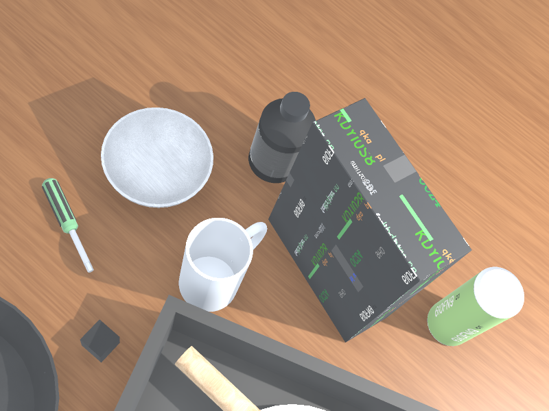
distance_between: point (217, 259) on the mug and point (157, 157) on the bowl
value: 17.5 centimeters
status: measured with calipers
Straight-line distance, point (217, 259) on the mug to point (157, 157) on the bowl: 17.5 centimeters.
